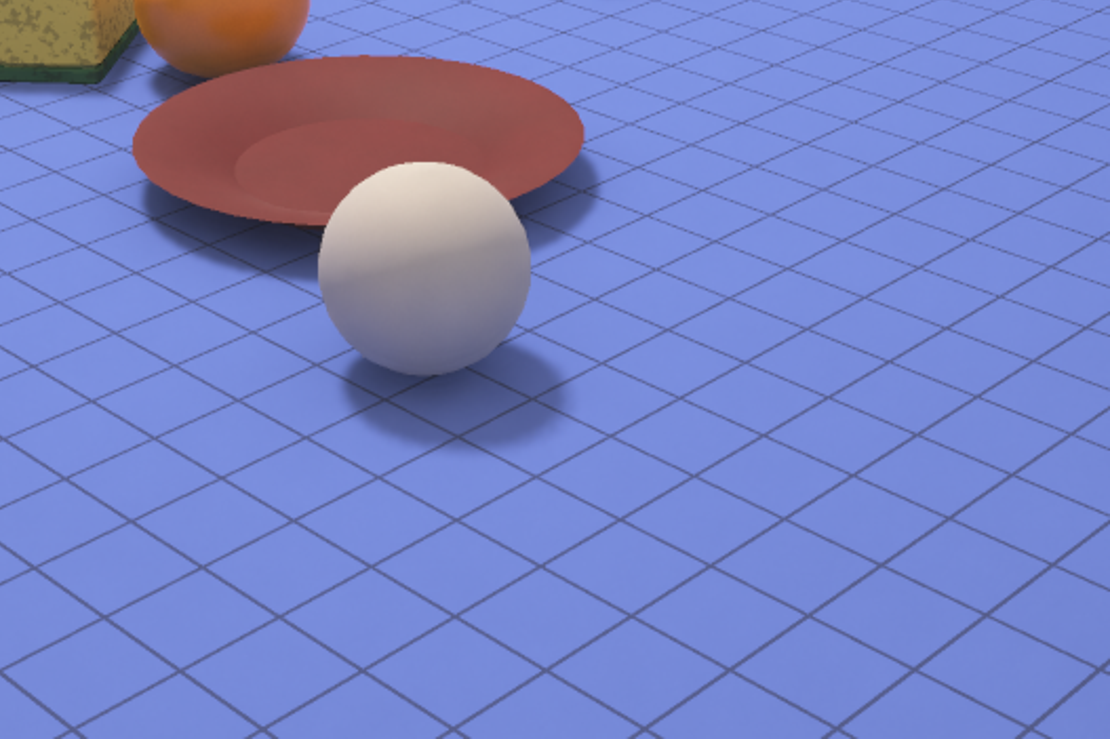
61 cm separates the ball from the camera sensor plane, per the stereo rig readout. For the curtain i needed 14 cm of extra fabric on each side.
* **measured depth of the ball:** 61 cm.
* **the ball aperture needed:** 6 cm.
